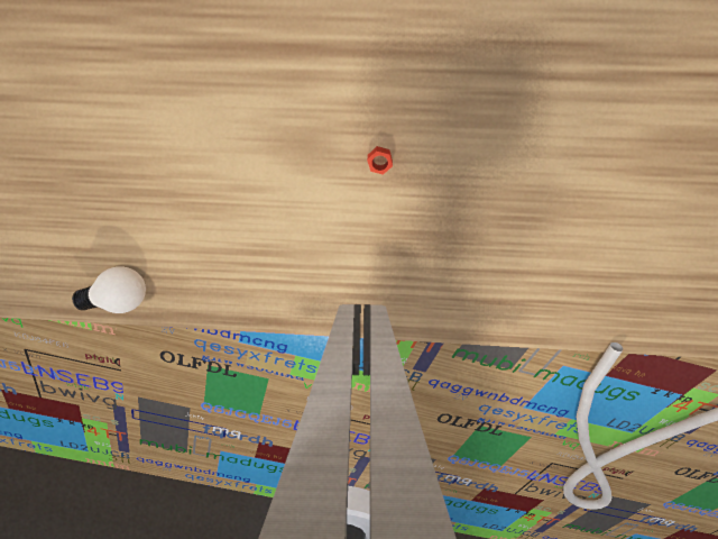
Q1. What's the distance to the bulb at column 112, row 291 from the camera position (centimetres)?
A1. 22.9 cm.

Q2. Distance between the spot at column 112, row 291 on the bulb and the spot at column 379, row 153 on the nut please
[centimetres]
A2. 15 cm.

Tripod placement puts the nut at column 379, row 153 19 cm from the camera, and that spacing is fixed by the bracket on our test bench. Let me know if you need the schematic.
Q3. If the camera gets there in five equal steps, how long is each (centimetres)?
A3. 3.8 cm.

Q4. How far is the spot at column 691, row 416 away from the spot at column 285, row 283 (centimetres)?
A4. 28.3 cm.

